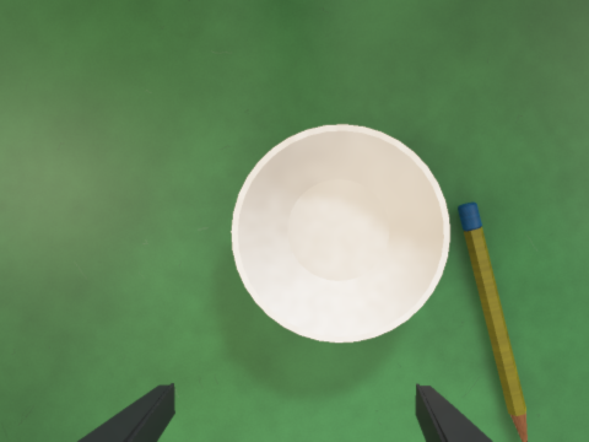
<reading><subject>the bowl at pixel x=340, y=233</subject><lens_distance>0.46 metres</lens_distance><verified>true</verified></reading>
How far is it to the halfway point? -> 0.23 metres.
